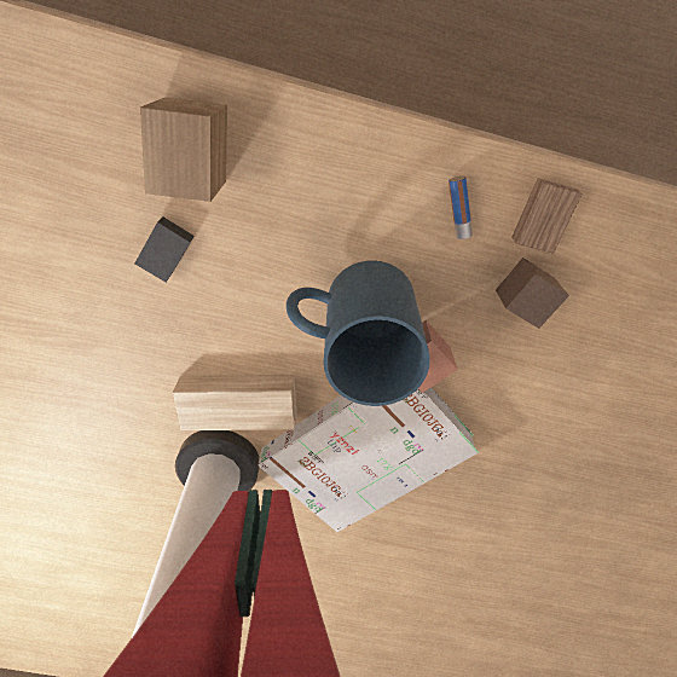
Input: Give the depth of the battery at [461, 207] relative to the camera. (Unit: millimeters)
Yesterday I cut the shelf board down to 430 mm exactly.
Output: 450 mm
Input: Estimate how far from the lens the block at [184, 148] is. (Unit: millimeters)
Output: 386 mm
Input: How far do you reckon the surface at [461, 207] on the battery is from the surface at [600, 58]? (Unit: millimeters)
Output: 891 mm
